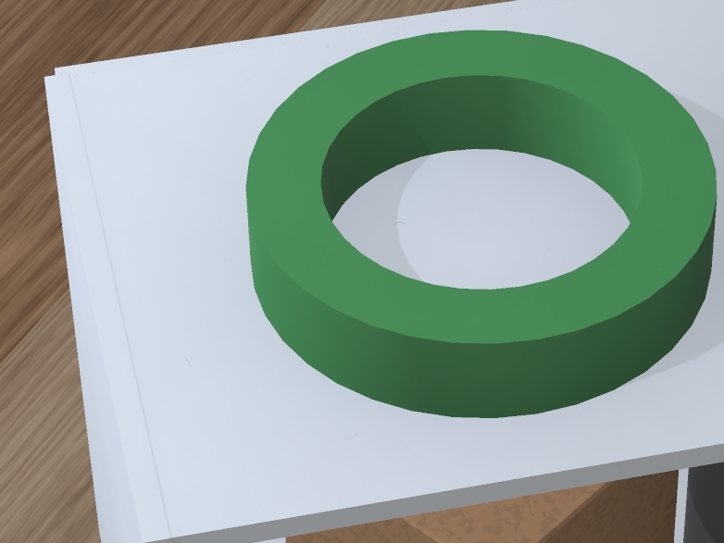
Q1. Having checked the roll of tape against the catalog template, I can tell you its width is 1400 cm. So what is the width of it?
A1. I think there's been a mix-up: it looks like 10.8 cm, not 1400 cm.

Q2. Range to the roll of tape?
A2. Looks like 70.3 cm.

